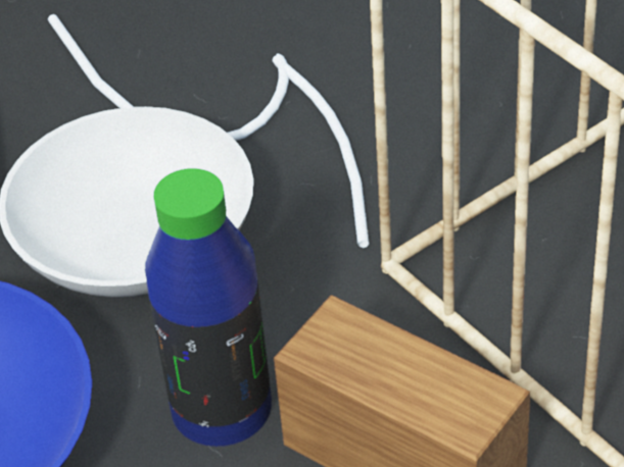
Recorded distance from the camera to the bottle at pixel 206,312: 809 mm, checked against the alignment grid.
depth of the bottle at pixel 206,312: 809 mm.
